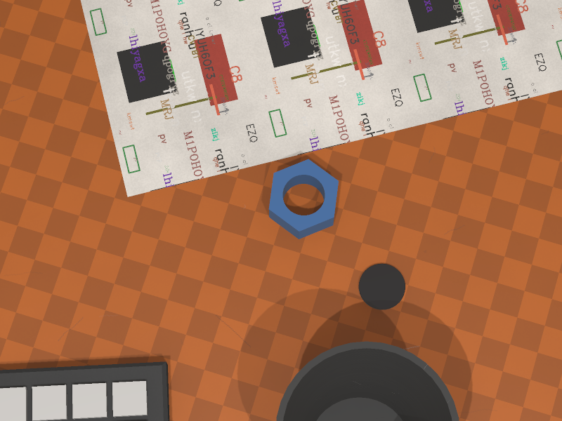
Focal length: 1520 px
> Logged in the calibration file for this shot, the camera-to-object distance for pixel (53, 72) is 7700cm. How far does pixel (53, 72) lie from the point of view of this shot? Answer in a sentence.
That 7700cm doesn't fit this picture. I'd estimate 77.8cm.
